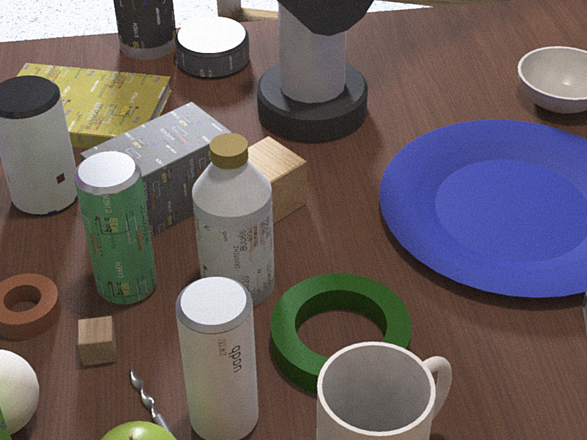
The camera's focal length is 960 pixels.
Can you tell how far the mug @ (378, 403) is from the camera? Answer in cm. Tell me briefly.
It's about 70.8 cm away.
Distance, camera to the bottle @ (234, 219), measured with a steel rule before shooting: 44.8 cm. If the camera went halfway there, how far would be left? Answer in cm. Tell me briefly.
It works out to 22.4 cm.
